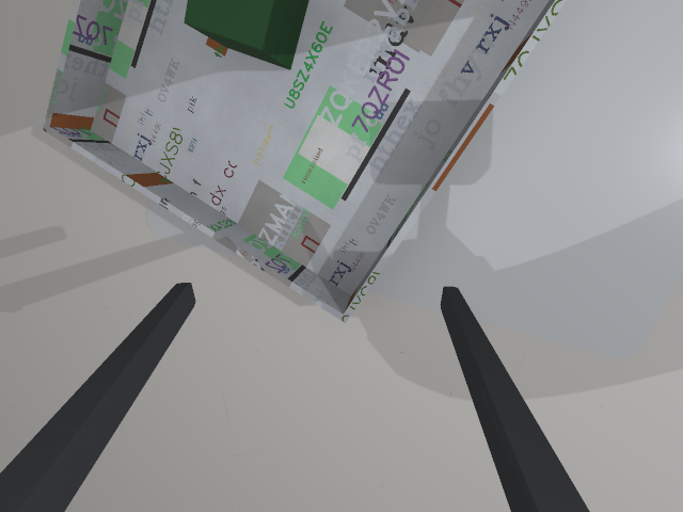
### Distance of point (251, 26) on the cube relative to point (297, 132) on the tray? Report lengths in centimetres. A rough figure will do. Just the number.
6

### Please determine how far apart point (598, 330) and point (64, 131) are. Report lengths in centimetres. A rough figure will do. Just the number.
35

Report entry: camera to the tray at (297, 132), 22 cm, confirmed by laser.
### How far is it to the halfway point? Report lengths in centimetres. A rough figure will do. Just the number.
11

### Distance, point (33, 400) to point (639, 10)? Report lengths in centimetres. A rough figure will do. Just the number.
54

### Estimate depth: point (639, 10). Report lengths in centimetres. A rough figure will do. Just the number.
17

